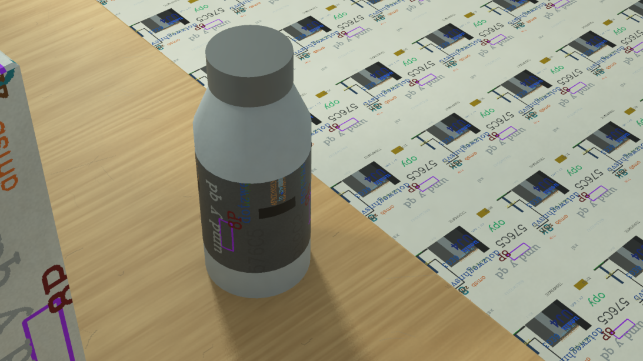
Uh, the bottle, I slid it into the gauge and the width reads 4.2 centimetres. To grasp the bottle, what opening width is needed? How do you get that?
Actual span: about 4.2 cm (given)
Answer: 4.2 cm
